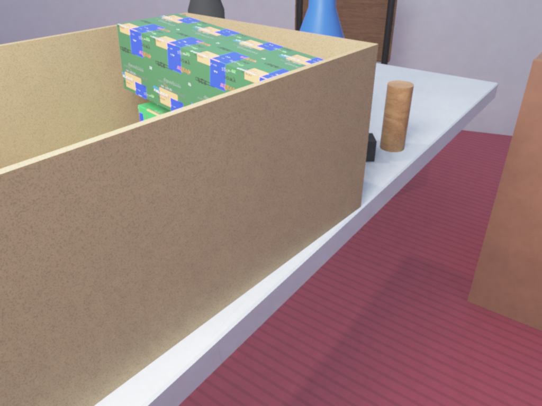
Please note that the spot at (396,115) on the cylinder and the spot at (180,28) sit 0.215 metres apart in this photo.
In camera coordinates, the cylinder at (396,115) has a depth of 0.45 metres.
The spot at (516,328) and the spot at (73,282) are 1.087 metres apart.
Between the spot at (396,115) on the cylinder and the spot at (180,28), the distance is 0.215 metres.
